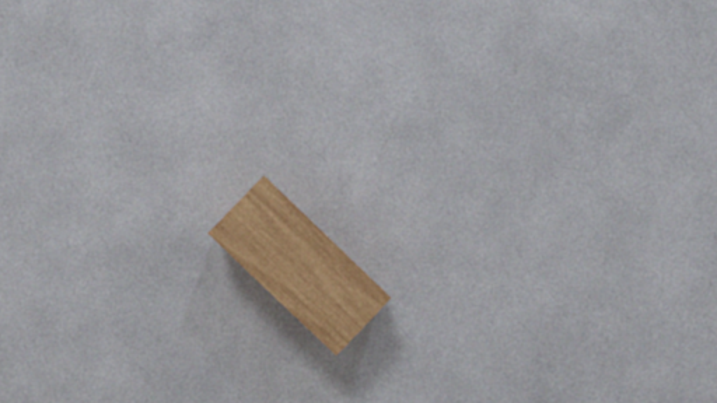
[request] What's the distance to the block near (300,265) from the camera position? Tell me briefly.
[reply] About 417mm from the camera.
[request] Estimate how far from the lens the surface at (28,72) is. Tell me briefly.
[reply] 443mm, roughly.
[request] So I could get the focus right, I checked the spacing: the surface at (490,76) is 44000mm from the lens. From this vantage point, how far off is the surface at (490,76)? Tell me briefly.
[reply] 44000mm can't be right. It looks like about 476mm.
